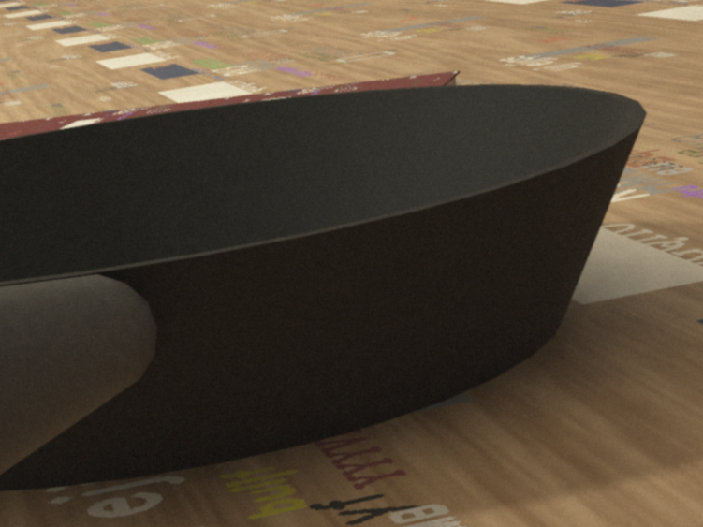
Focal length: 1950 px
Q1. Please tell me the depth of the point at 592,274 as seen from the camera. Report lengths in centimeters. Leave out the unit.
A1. 49.1

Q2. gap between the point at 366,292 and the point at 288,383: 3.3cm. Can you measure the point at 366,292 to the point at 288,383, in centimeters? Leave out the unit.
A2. 3.3

